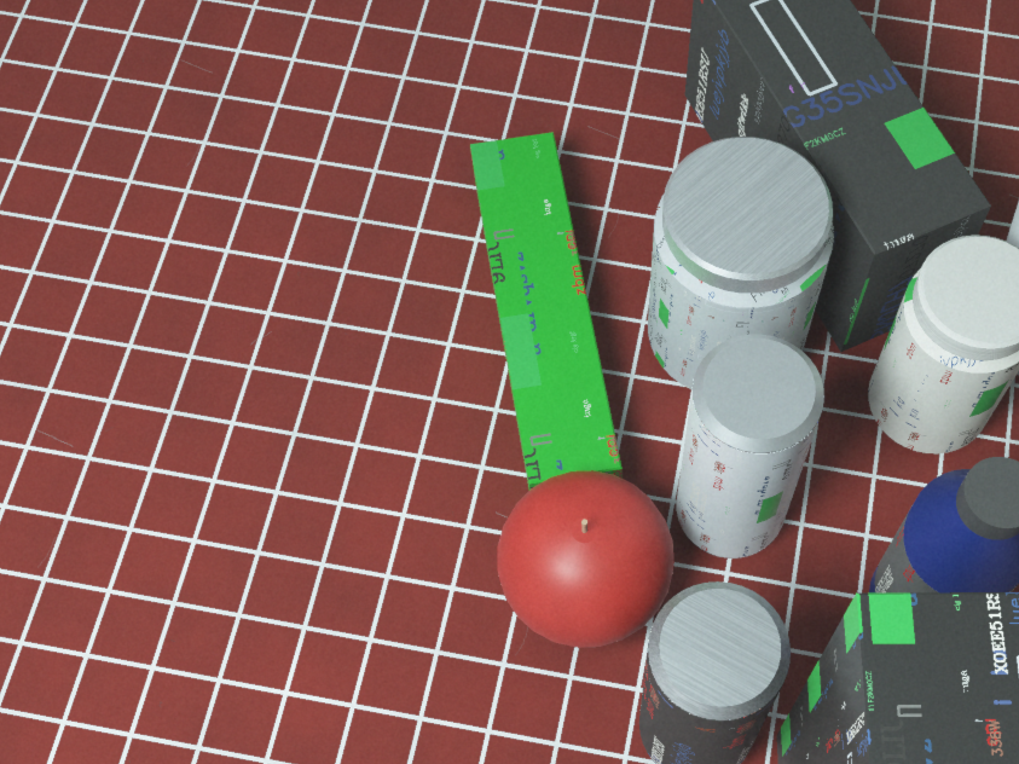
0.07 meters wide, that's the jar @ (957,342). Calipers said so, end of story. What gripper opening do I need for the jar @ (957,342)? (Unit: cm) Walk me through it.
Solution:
True size = 7.0 cm (from the question)
No estimate is needed, so the answer is 7.0 cm.
